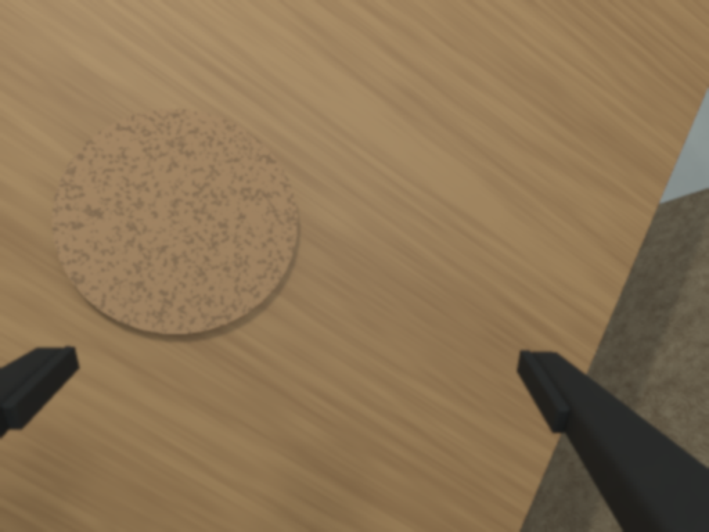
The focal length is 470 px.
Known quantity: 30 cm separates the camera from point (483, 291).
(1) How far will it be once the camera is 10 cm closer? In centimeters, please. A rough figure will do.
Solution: 20 cm
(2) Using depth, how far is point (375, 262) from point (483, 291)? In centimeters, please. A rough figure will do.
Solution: about 7 cm
